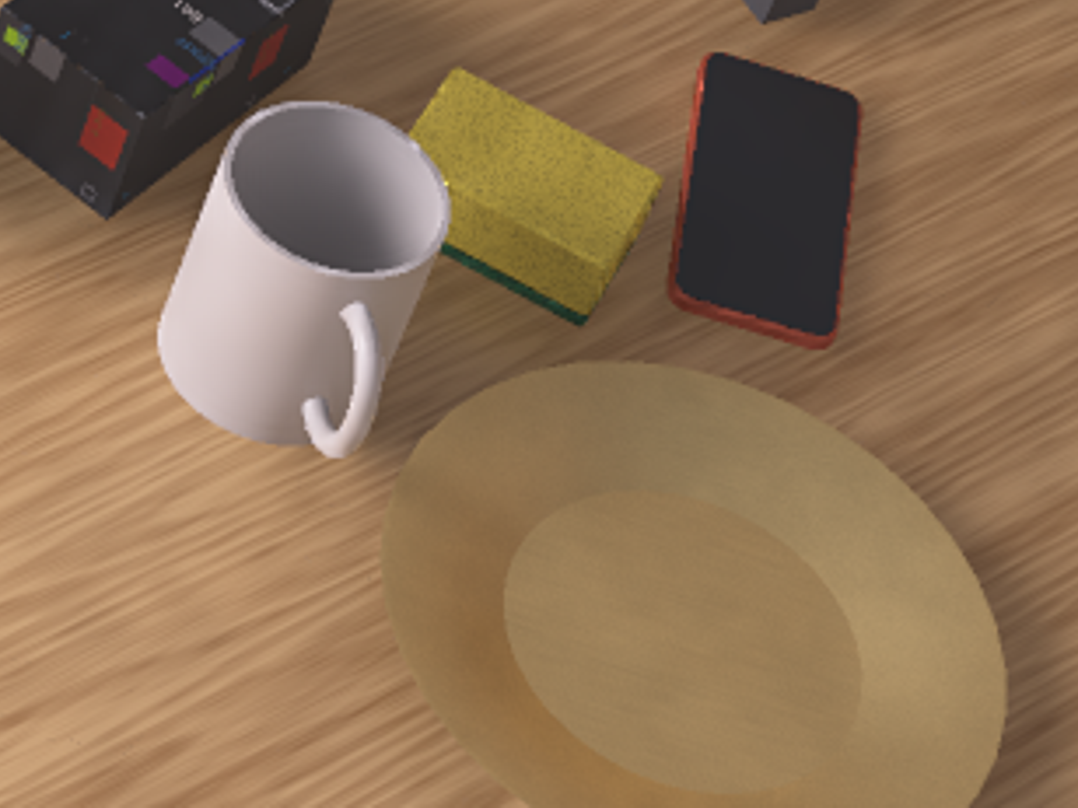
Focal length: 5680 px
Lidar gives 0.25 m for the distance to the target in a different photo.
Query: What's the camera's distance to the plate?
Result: Approximately 2.16 m.
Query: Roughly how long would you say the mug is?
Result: My estimate is 0.13 m.
